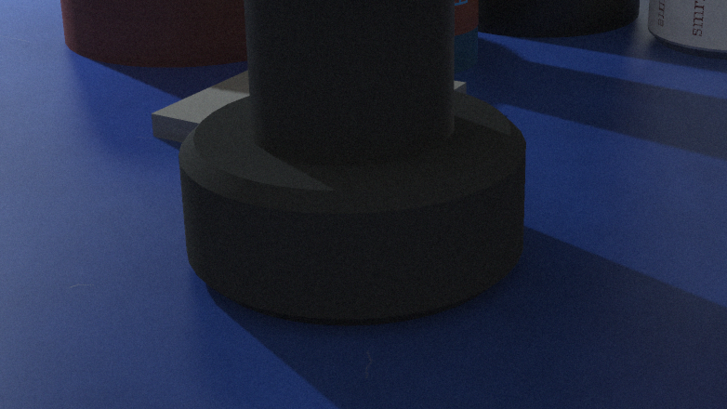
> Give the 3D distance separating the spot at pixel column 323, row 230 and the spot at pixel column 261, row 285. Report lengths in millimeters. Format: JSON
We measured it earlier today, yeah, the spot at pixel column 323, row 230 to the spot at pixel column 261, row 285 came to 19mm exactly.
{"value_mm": 19}
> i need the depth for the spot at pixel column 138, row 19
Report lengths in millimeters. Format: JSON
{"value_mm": 397}
